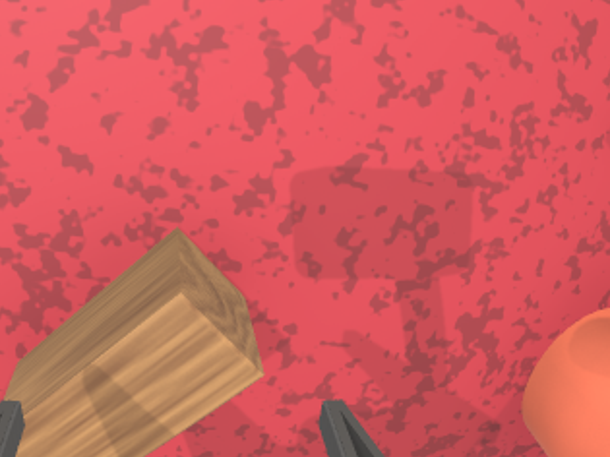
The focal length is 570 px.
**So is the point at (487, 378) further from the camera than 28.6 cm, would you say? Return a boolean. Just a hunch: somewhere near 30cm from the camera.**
False

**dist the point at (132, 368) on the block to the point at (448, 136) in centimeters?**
About 12.3 cm.

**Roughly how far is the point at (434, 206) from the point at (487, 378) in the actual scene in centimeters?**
About 8.6 cm.

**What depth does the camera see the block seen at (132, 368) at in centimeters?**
About 13.7 cm.

